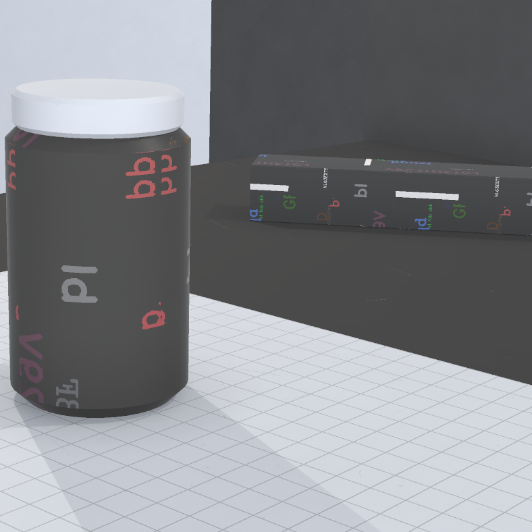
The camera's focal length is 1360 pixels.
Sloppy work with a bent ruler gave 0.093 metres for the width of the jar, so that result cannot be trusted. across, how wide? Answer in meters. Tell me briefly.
0.072 metres or so.
